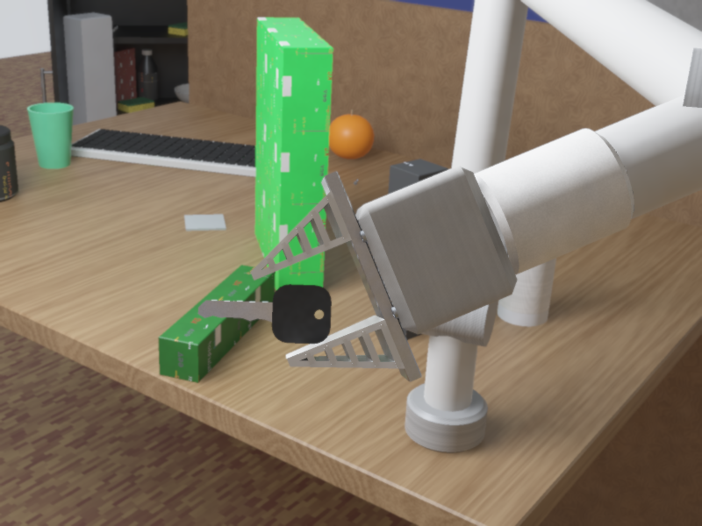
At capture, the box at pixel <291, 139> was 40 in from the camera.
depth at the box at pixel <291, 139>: 40 in
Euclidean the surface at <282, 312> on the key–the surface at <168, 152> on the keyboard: 46.8 in
